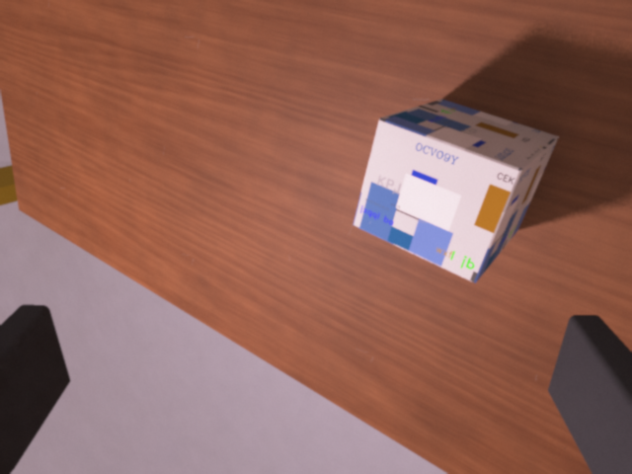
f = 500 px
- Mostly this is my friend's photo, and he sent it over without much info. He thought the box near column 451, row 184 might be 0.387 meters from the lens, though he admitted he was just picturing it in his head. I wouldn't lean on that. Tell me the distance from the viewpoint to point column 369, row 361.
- 0.395 meters
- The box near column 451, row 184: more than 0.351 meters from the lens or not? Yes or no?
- No
